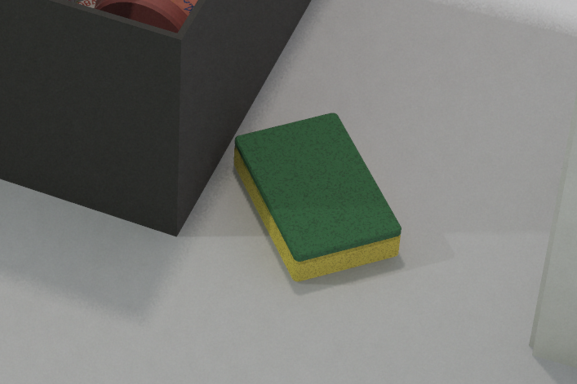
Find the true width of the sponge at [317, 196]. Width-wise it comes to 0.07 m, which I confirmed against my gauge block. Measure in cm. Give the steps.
Actual span = 7.0 cm (your figure)
Answer: 7.0 cm
